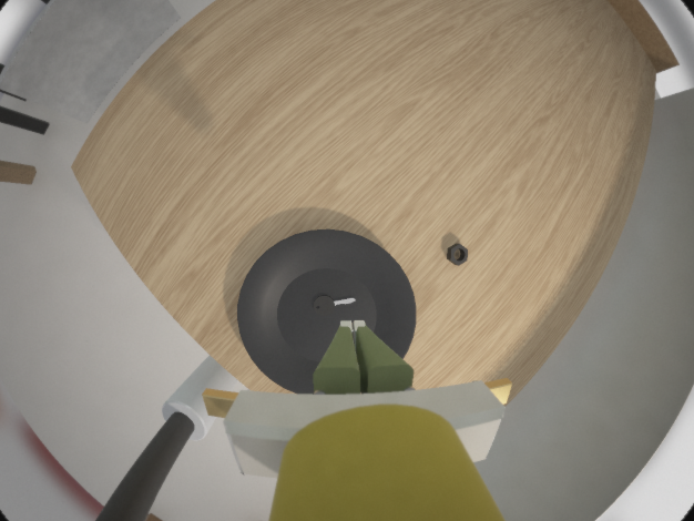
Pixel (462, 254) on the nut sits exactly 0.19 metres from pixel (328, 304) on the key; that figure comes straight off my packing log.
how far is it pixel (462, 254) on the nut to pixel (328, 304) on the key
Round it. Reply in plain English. In the real scene, pixel (462, 254) on the nut and pixel (328, 304) on the key are separated by 0.19 metres, point to point.
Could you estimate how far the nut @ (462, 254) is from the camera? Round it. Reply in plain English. In camera coordinates, the nut @ (462, 254) has a depth of 0.33 metres.
